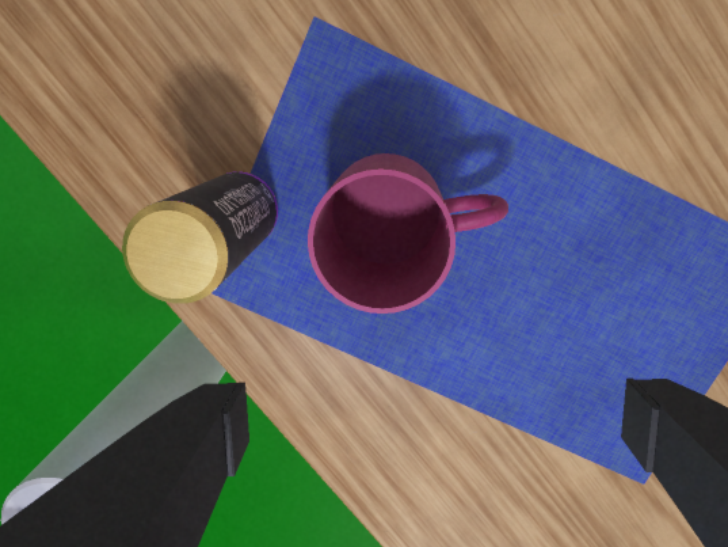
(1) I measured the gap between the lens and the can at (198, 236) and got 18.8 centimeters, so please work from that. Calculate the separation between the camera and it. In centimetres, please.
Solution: 18.8 centimeters
